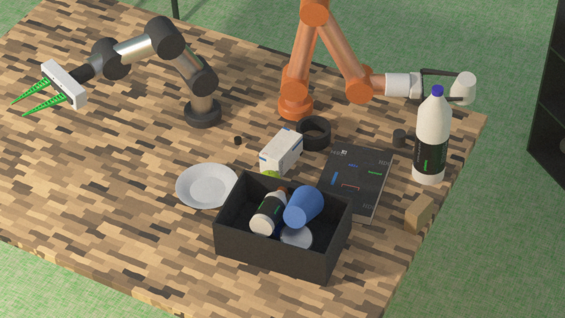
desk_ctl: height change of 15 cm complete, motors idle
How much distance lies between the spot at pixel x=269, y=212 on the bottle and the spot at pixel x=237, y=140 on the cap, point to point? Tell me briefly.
~42 cm
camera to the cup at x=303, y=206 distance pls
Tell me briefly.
The camera is 242 cm from the cup at x=303, y=206.
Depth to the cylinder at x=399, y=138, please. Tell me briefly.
Its depth is about 275 cm.
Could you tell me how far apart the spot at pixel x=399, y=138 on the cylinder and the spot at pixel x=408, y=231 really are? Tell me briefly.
About 31 cm apart.
